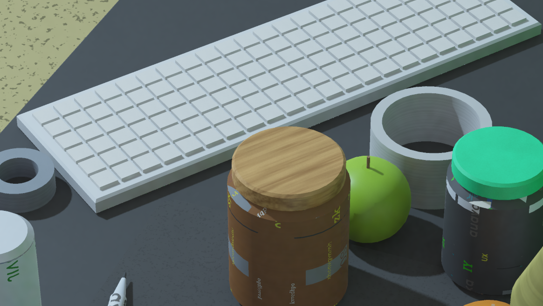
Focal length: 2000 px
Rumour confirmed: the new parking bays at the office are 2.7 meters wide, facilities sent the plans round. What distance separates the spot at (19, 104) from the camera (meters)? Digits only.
2.94
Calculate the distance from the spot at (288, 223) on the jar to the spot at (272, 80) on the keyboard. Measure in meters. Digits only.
0.29
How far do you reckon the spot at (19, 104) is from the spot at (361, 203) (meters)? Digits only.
1.55
